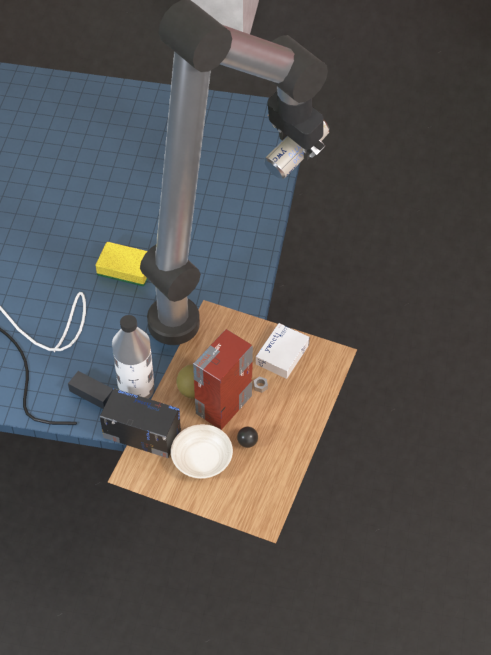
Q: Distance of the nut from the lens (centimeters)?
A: Around 236 cm.
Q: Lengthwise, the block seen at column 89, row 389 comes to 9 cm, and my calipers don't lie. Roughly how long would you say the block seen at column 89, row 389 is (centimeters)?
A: 9 cm end to end.
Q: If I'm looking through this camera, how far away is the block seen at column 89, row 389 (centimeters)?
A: The camera is 245 cm from the block seen at column 89, row 389.
